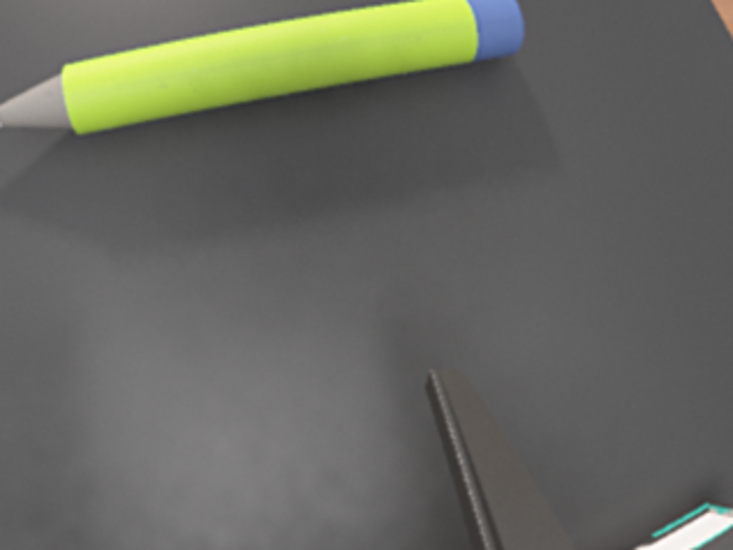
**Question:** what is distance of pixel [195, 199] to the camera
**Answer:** 138 mm

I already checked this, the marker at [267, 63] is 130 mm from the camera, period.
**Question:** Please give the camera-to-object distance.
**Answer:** 130 mm

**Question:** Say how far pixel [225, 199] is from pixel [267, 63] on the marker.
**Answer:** 33 mm

